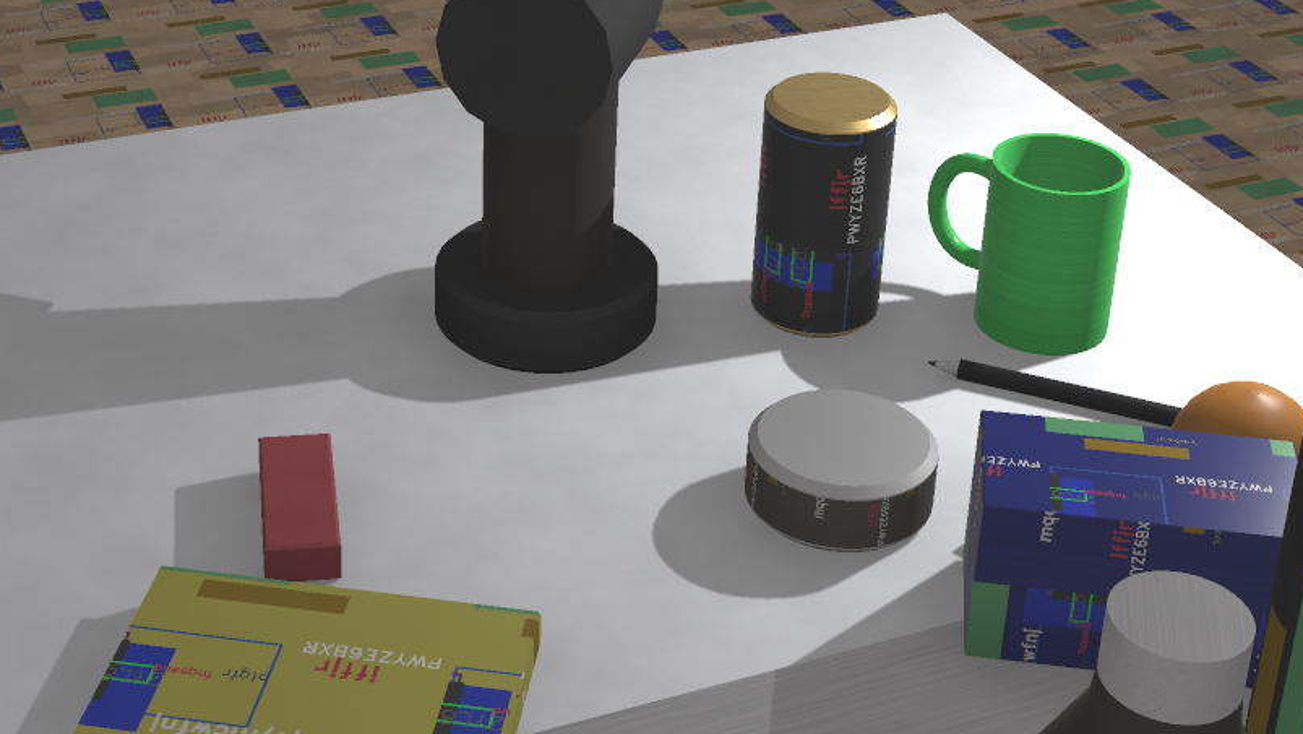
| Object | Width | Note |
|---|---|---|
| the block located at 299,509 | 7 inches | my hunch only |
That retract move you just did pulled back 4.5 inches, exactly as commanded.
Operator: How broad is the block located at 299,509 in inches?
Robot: I'd put it at 1.3 inches.
